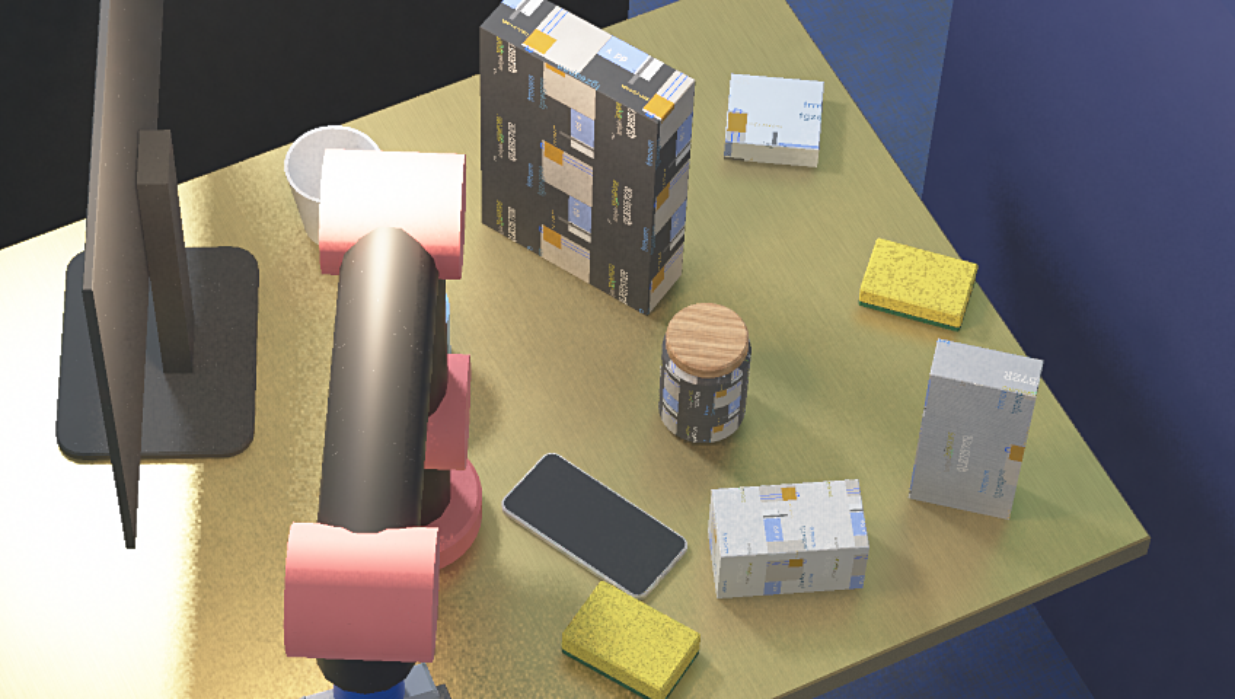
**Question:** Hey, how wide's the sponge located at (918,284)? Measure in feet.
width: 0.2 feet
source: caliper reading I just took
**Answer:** 0.2 feet

